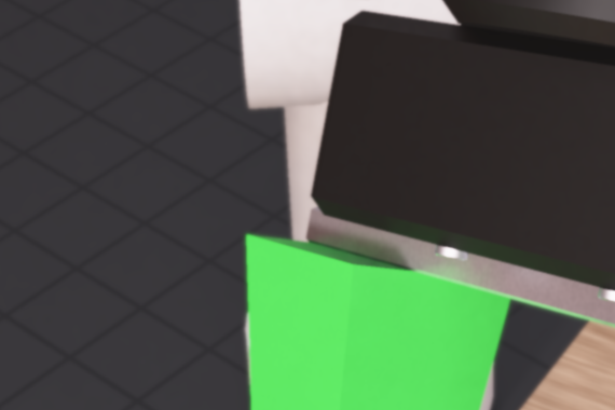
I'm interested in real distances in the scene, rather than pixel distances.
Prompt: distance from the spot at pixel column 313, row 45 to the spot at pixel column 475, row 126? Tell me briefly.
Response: Around 25.6 centimeters.

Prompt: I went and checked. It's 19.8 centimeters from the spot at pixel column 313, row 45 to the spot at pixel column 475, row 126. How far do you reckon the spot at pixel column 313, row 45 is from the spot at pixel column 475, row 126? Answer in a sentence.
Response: That's given as 19.8 centimeters.

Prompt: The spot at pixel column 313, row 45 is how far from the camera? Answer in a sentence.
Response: The camera is 45.2 centimeters from the spot at pixel column 313, row 45.

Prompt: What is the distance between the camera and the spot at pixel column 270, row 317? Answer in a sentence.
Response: The camera is 28.3 centimeters from the spot at pixel column 270, row 317.

